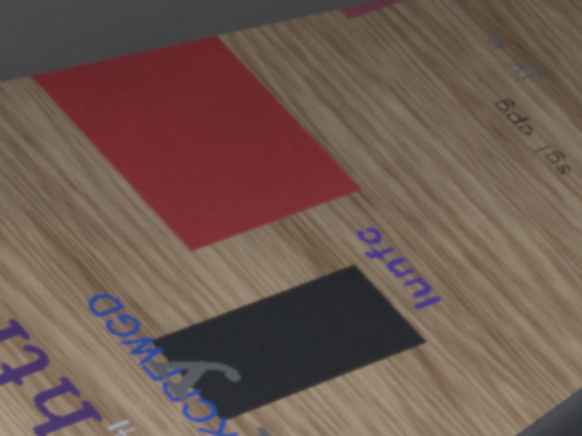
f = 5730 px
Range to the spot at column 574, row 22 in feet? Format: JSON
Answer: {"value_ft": 5.4}
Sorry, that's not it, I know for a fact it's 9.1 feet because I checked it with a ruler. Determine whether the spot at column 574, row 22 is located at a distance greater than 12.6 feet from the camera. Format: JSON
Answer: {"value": false}
